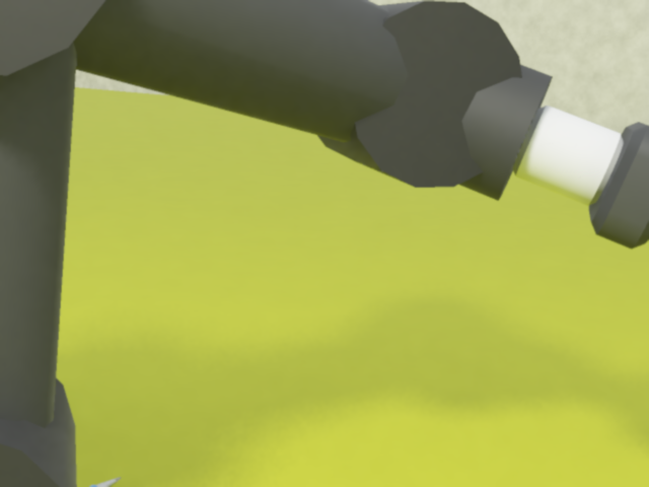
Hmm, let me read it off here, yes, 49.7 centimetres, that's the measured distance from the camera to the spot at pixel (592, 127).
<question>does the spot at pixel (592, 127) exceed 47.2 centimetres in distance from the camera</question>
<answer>yes</answer>
